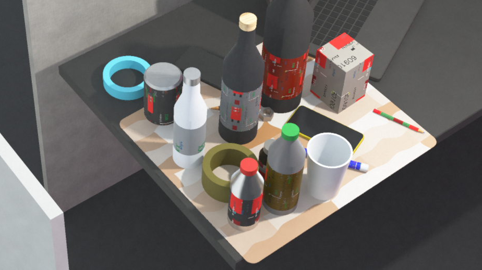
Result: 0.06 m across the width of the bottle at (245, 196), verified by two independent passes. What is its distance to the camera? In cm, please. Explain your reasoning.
Actual size ≈ 6.0 cm (from the question)
Edge pixels: (229, 192), (261, 196)
Size in pixels = √((261 - 229)² + (196 - 192)²) = 32 px
Focal length ≈ 1050 px
Distance from the camera = focal length × actual size / size in pixels = 1050 × 6.0 / 32 = 196.9 cm
